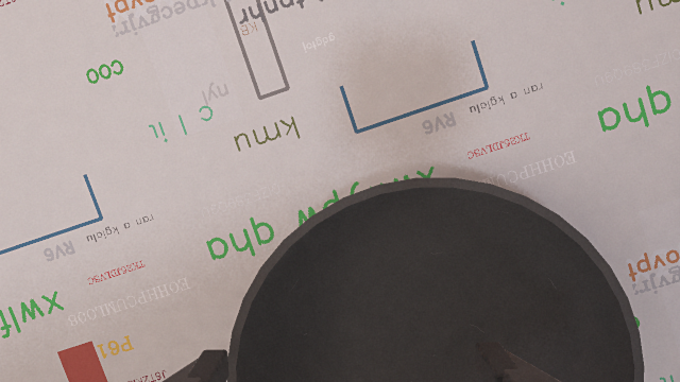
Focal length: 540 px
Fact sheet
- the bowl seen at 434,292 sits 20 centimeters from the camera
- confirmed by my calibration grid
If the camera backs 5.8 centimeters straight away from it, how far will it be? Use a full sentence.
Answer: That comes to 25.8 centimeters.
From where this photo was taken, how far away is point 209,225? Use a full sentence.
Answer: In camera coordinates, point 209,225 has a depth of 20.4 centimeters.
